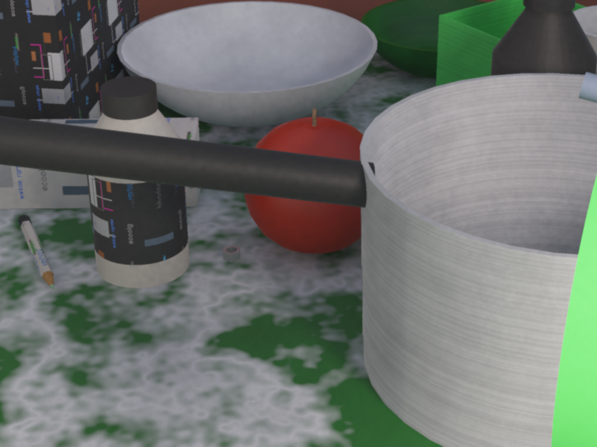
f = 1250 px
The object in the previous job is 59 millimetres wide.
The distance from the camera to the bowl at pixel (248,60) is 979 millimetres.
